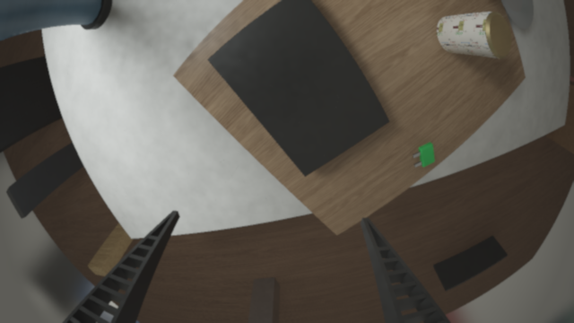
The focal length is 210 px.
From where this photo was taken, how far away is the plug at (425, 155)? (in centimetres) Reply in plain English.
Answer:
The plug at (425, 155) sits 34.2 centimeters from the camera.
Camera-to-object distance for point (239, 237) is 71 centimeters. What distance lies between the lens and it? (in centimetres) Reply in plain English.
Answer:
Point (239, 237) has a depth from the camera of 71 centimeters.
